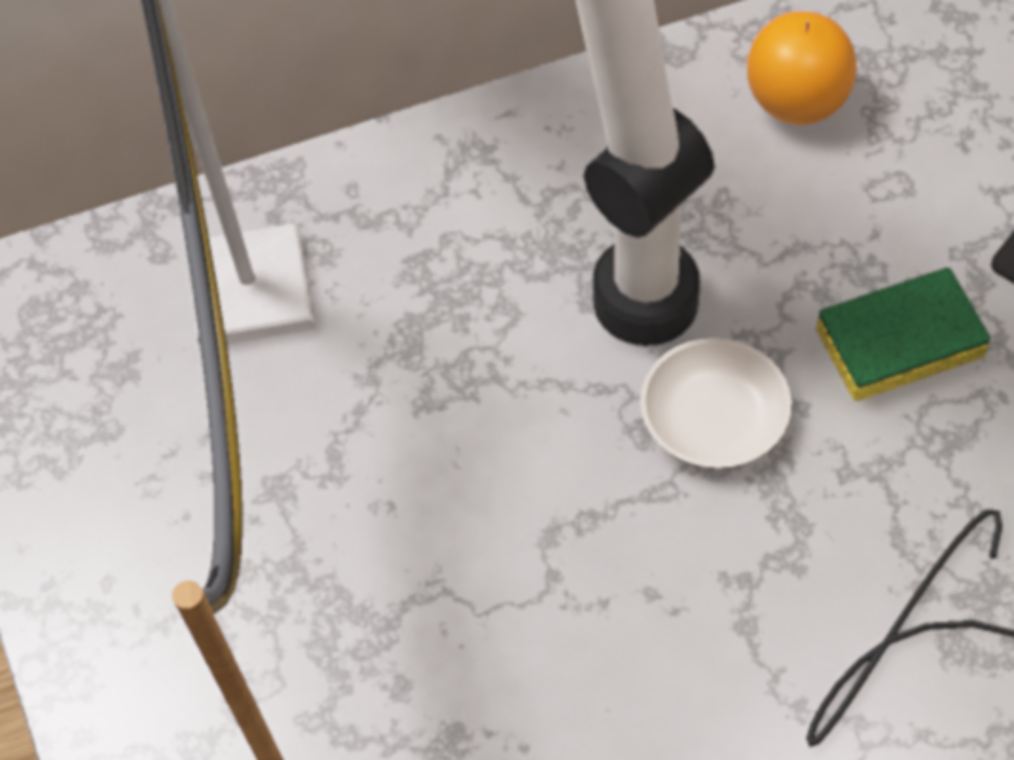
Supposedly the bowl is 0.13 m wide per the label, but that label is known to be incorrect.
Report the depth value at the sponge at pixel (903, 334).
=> about 1.24 m
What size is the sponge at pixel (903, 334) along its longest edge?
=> about 0.11 m
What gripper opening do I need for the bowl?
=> about 0.1 m
